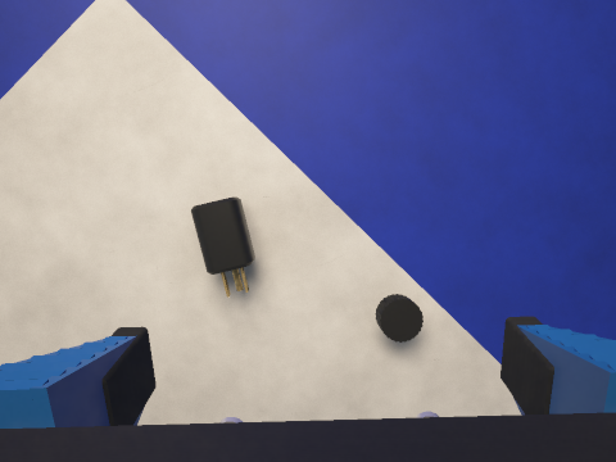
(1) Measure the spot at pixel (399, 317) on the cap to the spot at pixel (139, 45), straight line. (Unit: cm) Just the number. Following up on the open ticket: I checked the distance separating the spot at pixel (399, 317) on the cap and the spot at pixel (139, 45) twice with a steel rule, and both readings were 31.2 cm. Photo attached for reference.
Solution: 31.2
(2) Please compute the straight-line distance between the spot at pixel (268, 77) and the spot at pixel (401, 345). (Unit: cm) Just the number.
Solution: 26.2
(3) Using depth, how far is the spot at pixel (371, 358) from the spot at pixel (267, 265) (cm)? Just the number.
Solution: 12.5
